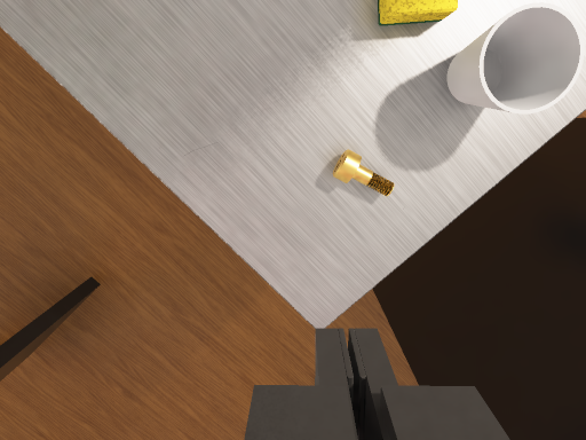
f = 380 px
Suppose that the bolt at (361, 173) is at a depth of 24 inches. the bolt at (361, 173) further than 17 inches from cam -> Yes
